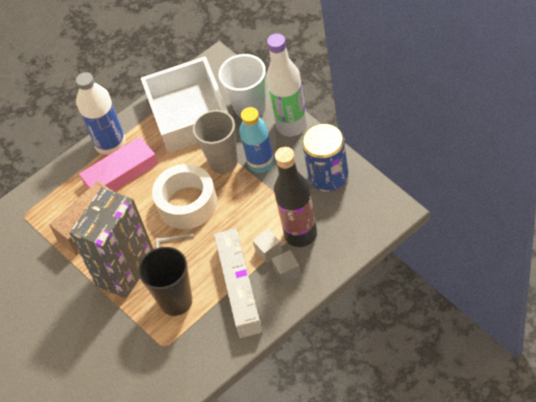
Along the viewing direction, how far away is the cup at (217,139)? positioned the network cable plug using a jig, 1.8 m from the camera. About 2.2 m.
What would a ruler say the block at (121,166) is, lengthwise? About 0.14 m.
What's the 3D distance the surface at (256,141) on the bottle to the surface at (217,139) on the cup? About 0.11 m.
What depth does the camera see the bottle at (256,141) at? About 2.12 m.
